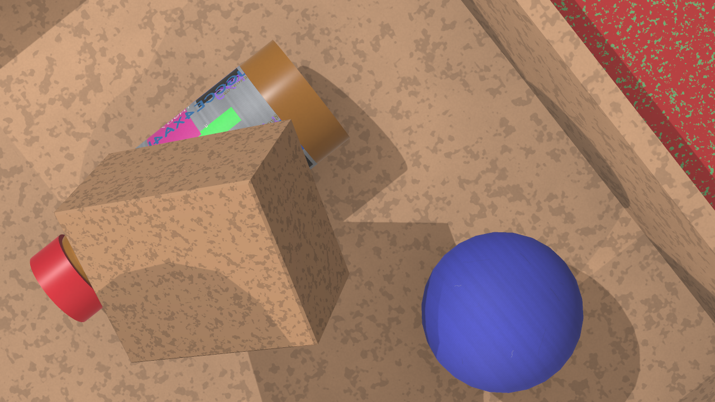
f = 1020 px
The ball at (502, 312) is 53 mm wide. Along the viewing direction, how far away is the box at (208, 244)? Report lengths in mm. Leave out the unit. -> 286
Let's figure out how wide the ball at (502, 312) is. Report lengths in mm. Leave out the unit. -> 53
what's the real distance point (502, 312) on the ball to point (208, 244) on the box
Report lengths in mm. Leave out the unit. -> 98
